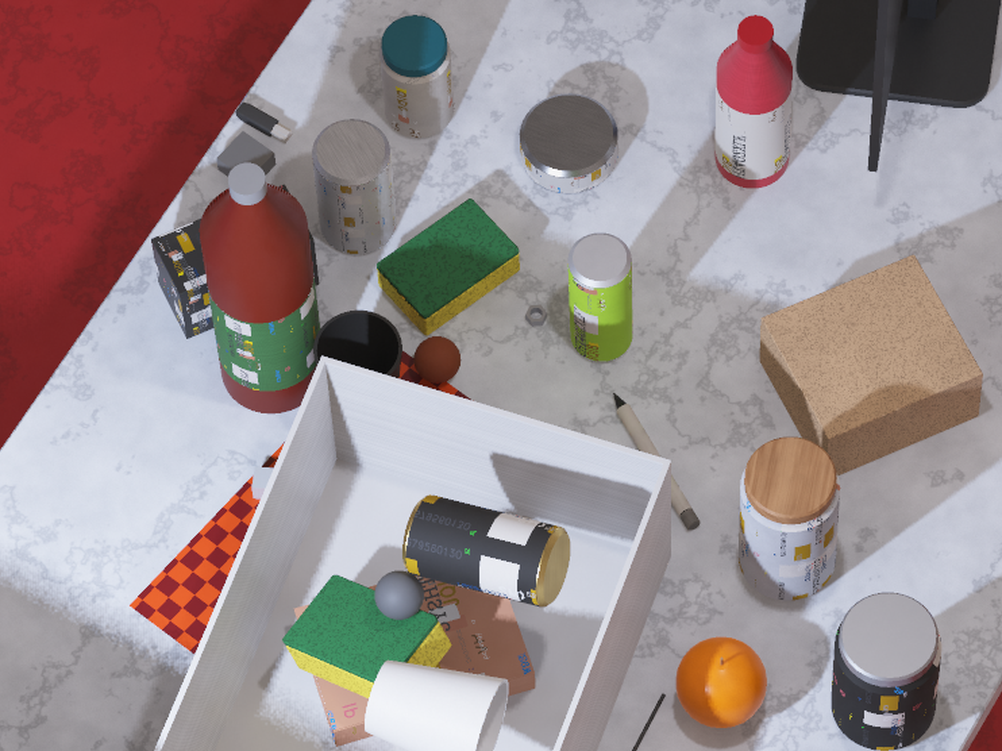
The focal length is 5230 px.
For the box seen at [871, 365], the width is 0.5 ft.
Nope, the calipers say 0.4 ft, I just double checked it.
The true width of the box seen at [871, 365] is 0.4 ft.
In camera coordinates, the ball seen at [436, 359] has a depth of 11.2 ft.
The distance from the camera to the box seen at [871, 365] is 11.1 ft.
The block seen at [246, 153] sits 11.5 ft from the camera.
